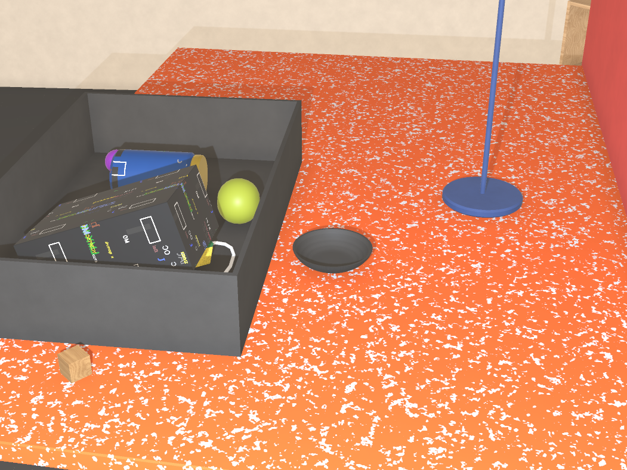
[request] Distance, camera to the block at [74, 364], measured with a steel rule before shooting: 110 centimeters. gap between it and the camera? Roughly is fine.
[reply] 110 centimeters
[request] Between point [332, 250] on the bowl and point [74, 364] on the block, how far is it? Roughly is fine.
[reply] 45 centimeters
